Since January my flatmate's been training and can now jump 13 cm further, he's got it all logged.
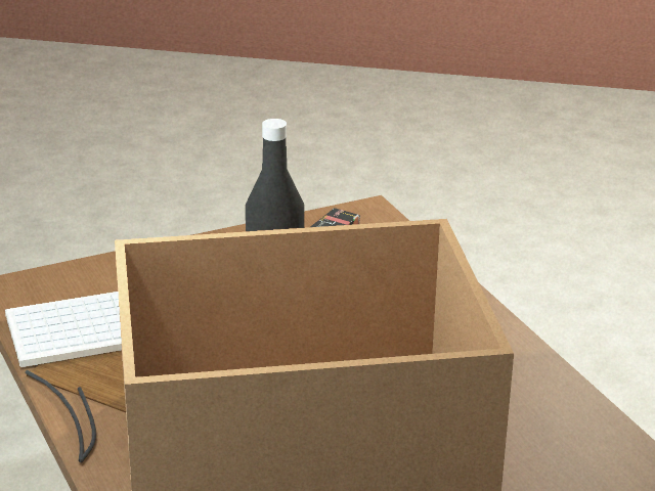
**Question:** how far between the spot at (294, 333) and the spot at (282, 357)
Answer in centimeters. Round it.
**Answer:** About 4 cm apart.

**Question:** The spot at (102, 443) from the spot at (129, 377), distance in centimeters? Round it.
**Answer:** Close to 30 cm.

